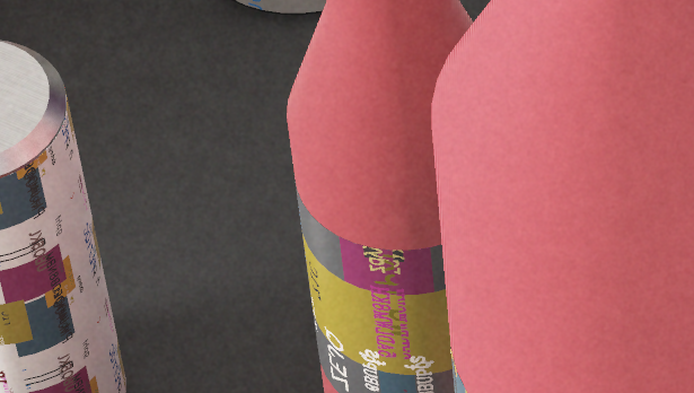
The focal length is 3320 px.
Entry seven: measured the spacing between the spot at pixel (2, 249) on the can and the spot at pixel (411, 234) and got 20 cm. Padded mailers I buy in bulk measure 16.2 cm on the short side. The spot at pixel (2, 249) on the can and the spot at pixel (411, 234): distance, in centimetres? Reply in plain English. Straight-line distance, the spot at pixel (2, 249) on the can to the spot at pixel (411, 234): 20 cm.
